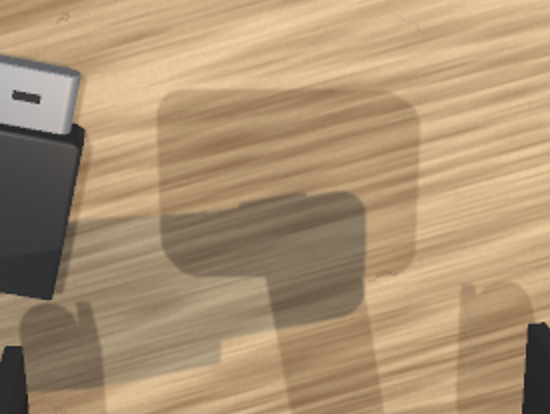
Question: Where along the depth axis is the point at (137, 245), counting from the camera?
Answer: Around 18.2cm

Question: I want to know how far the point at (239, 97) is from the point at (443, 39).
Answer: Around 3.5cm

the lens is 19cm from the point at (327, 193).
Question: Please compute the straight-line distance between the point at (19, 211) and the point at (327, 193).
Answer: Around 5.4cm

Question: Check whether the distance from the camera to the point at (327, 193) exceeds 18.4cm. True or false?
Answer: True

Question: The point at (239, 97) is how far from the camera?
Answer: Around 18.1cm

